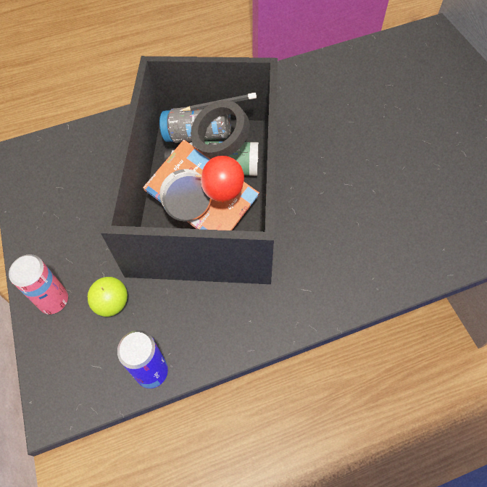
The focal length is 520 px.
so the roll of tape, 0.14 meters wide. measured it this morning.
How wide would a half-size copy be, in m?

0.07 meters

